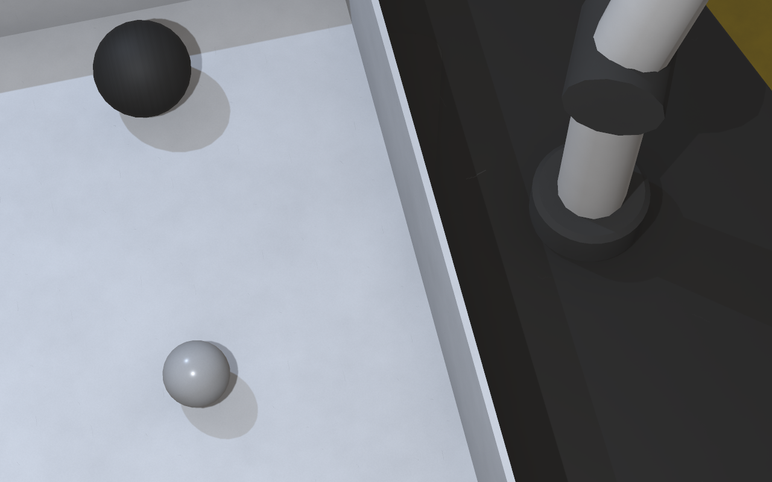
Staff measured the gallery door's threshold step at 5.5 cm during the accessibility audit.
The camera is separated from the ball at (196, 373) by 110.4 cm.
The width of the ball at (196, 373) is 4.2 cm.
